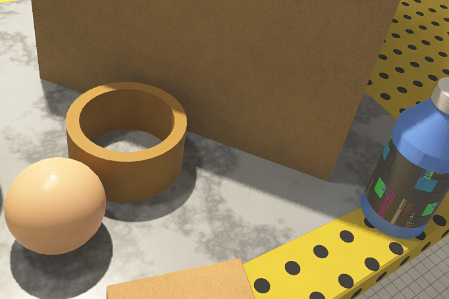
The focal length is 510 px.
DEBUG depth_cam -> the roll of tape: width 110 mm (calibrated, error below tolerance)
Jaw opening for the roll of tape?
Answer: 110 mm wide.
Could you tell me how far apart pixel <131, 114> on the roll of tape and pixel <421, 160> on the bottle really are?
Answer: Straight line: 309 mm.
